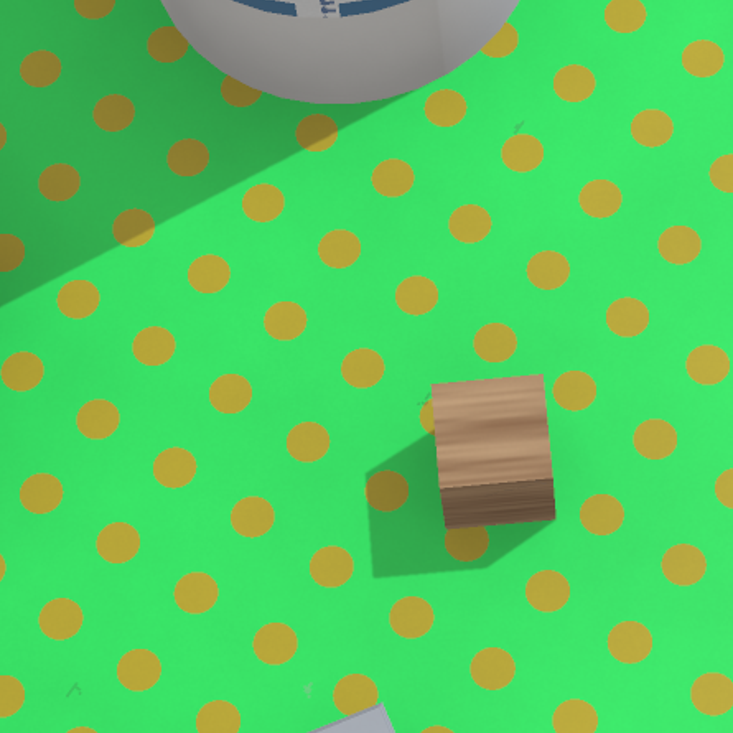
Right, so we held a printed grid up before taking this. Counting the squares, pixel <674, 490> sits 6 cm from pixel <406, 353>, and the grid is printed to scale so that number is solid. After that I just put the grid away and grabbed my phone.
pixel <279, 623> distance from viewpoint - 77 cm
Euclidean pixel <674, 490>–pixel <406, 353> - 6 cm
